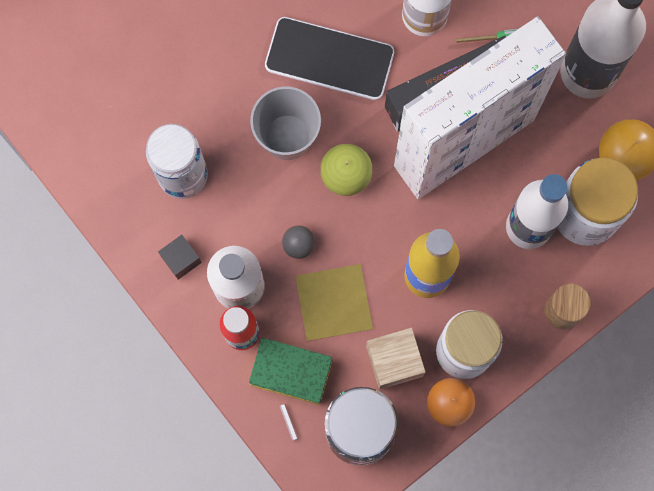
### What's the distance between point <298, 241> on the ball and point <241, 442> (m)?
About 0.81 m

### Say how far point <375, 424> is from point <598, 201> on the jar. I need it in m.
About 0.38 m

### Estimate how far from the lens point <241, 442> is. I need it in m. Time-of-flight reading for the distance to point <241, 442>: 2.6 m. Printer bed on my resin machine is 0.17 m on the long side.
2.6 m

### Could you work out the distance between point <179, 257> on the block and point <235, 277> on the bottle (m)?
About 0.14 m

